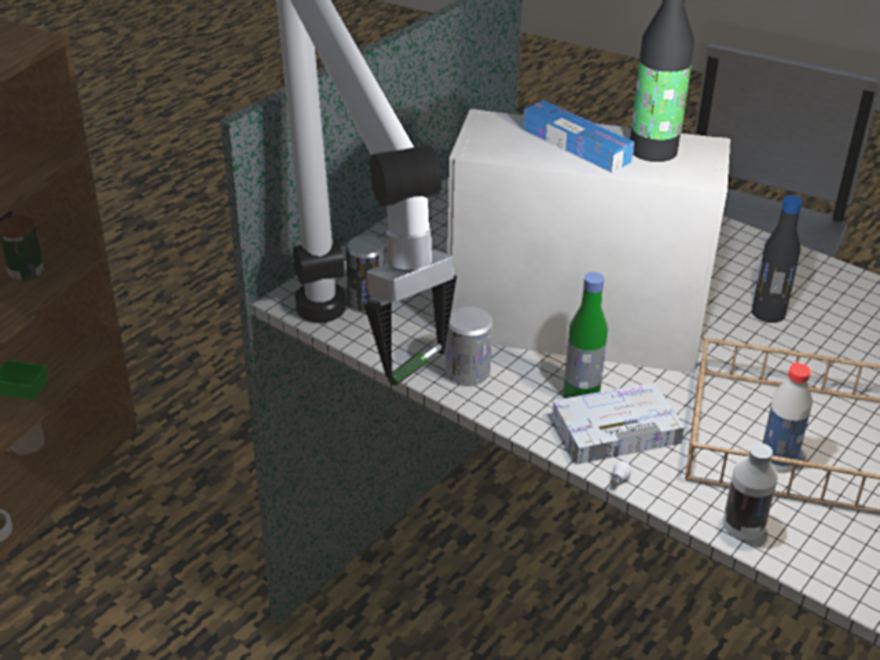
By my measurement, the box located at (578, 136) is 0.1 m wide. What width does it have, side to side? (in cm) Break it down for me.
Actual size ≈ 10.0 cm (from the question)
No estimate is needed, so the answer is 10.0 cm.
